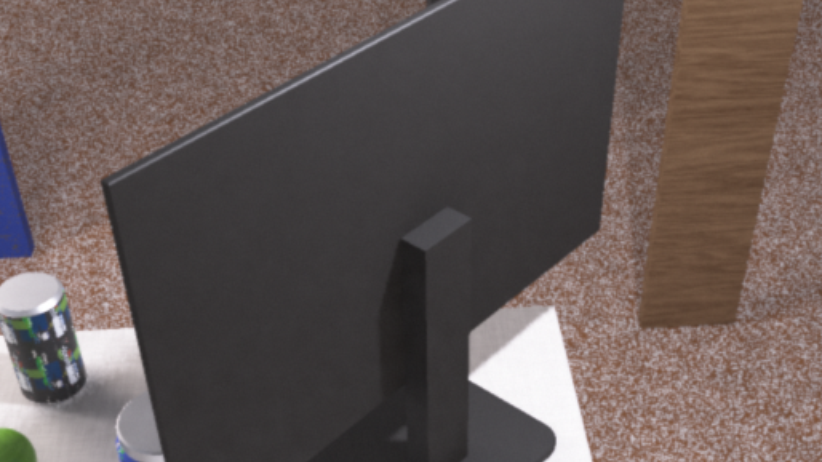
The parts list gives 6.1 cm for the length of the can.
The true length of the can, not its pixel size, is 6.1 cm.
